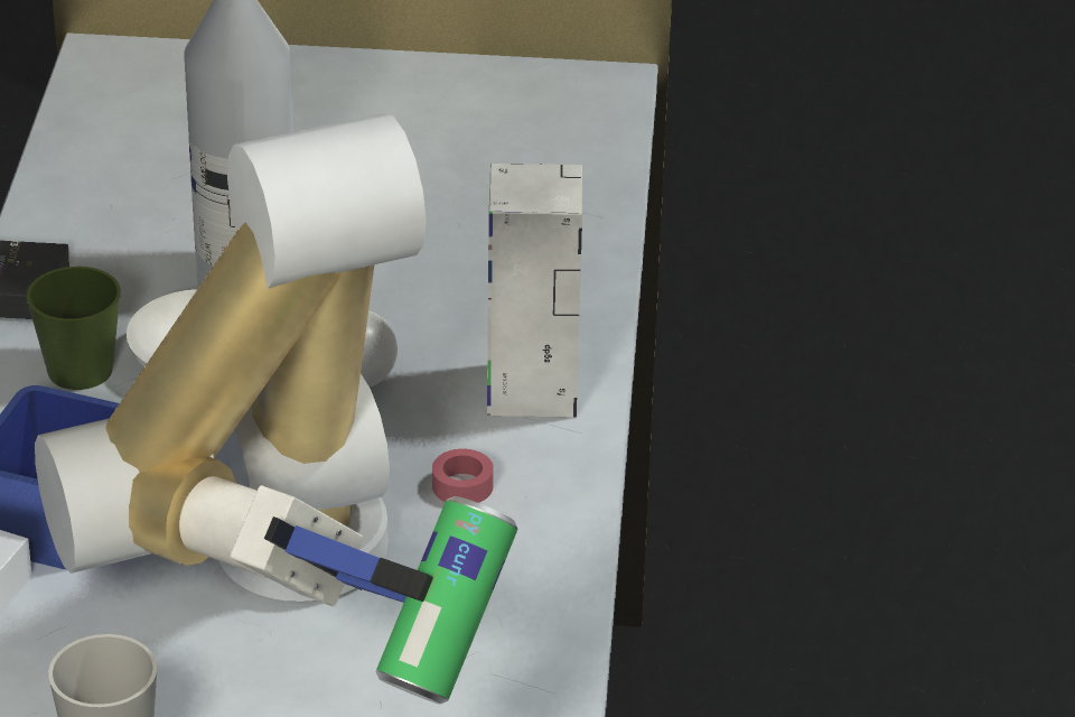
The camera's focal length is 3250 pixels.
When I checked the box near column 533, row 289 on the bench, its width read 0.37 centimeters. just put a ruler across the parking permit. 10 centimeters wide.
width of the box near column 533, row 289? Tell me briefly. About 7 centimeters, going by the photo. Is 0.37 centimeters a typo?
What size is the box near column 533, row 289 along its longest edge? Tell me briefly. 22 centimeters.
